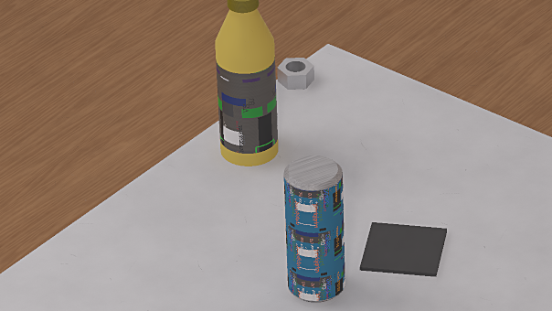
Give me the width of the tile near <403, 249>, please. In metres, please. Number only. 0.07
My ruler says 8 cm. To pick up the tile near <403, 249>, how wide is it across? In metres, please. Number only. 0.08
